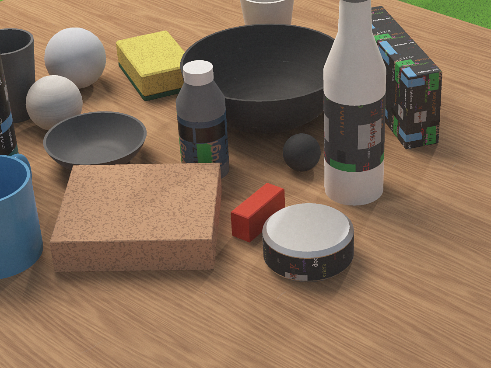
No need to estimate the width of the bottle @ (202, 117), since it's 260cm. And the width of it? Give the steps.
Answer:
260cm can't be right, so I'll go by the picture.
Depth ~ 116.0 cm
Edge pixels: (177, 121), (226, 118)
Apparent size = sqrt((226 - 177)**2 + (121 - 118)**2) = 49 px
Focal length ~ 1140 px
Actual size = depth * apparent size / focal length = 116.0 * 49 / 1140 = 5.0 cm
